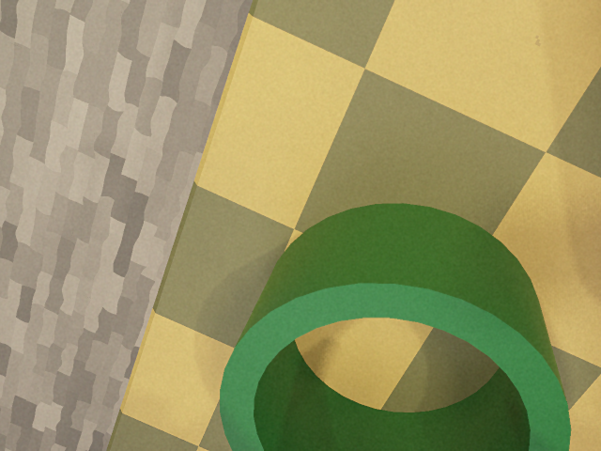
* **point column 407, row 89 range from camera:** 167 millimetres
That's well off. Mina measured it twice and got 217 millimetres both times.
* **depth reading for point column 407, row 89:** 217 millimetres
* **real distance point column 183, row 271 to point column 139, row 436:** 117 millimetres
